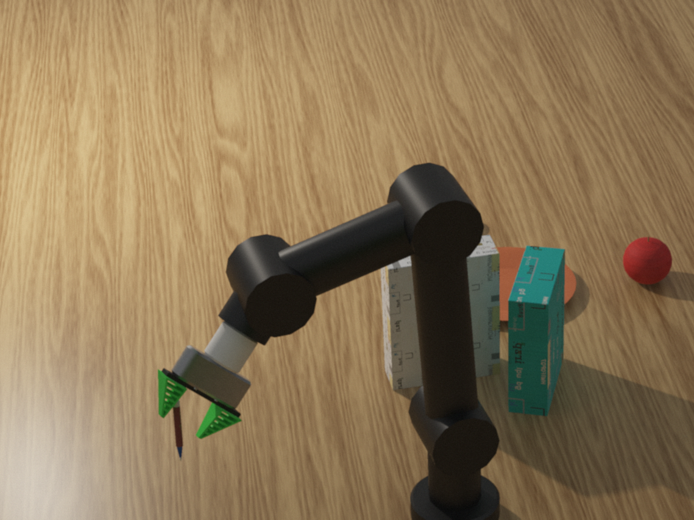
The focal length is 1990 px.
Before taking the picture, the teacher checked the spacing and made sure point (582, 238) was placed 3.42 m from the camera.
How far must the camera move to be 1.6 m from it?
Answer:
1.82 m
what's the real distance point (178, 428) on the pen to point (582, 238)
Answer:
roughly 1.07 m
